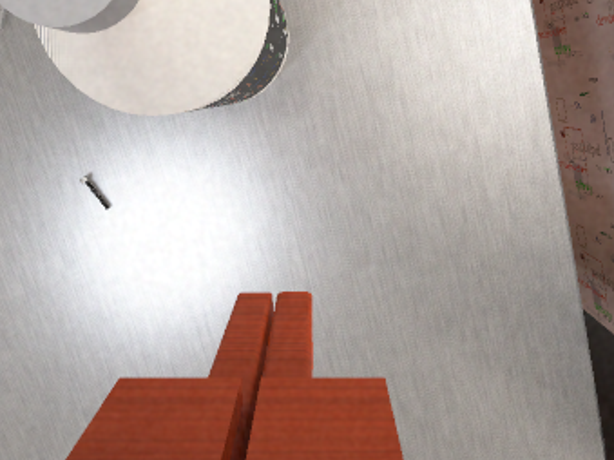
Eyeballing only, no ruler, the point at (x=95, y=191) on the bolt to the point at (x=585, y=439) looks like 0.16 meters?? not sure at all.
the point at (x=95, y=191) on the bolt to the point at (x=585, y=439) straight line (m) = 0.32
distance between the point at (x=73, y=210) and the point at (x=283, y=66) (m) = 0.14
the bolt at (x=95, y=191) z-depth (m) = 0.32
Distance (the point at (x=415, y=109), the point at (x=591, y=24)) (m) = 0.42
